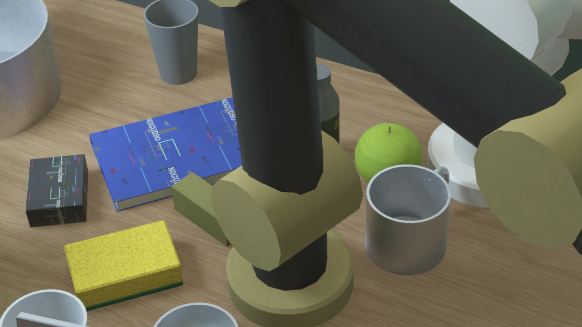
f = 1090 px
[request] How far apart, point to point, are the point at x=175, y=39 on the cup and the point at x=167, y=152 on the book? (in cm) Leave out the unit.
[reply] 16
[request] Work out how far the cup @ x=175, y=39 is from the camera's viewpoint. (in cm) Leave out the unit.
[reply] 140.2
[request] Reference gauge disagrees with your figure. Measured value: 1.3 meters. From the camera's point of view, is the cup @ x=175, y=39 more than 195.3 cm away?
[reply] No.
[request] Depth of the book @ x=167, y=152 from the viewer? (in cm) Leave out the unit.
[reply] 123.9
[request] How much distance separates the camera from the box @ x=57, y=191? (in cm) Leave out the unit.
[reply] 118.1
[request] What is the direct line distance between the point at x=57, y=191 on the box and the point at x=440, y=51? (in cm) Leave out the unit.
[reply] 55.1
